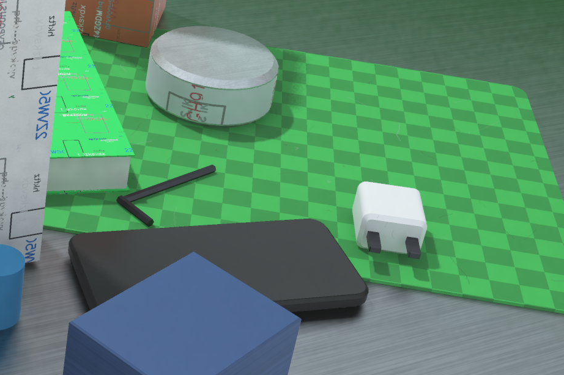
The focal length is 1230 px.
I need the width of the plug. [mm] 41 millimeters
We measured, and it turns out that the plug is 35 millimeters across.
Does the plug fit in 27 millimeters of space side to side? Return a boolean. false
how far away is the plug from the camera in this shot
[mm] 578 millimeters
